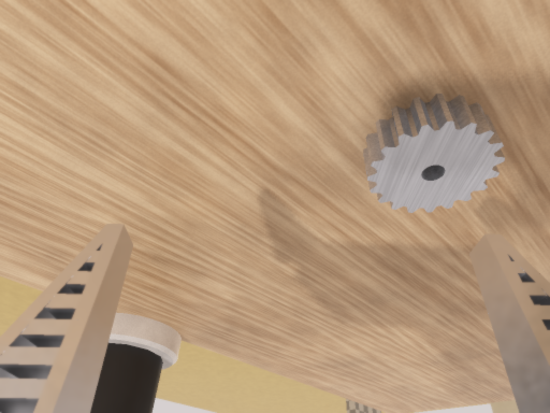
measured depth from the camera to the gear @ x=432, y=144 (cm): 13.4
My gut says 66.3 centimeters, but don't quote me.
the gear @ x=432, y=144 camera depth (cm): 13.4
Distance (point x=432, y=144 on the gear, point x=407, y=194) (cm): 2.7
